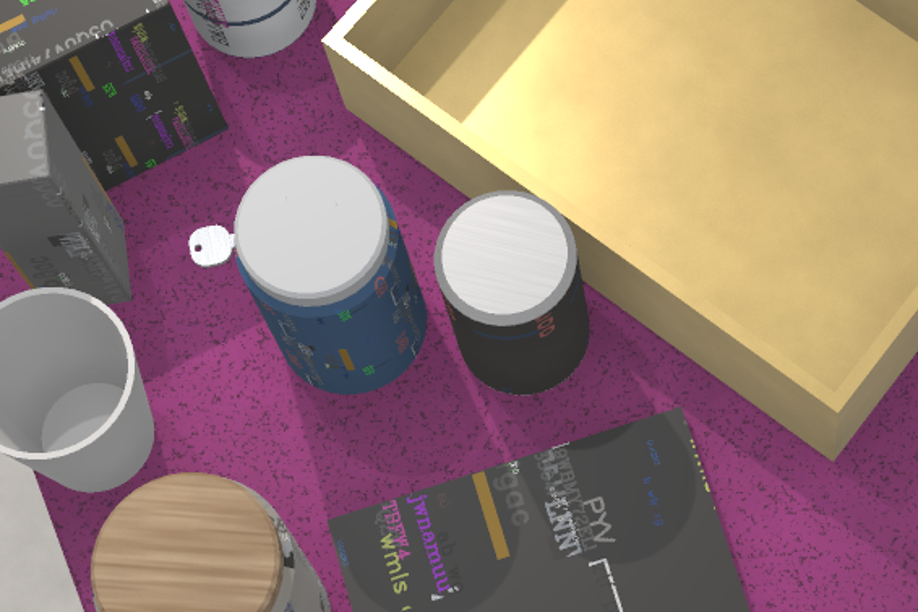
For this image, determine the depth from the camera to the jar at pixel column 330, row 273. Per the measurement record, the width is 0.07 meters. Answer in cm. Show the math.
Actual size ≈ 7.0 cm (given)
Edge pixels: (259, 311), (403, 239)
Size in pixels = sqrt((403 - 259)^2 + (311 - 239)^2) = 161 px
Focal length ≈ 2820 px
Distance = focal length * actual size / size in pixels = 2820 * 7.0 / 161 = 122.6 cm
